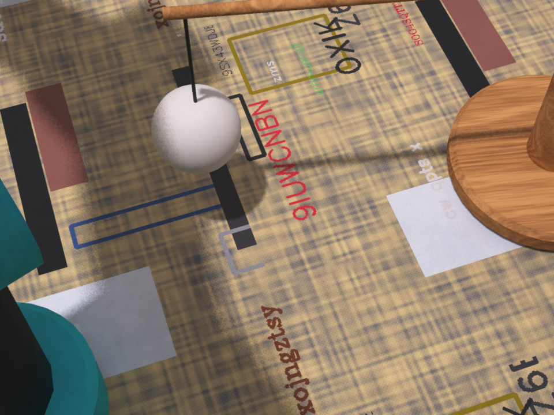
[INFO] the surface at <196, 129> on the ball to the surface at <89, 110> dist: 4.6 inches.
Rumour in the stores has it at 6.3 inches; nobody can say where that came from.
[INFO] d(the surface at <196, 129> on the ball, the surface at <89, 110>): 4.6 inches.
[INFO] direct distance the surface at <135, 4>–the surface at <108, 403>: 9.4 inches.
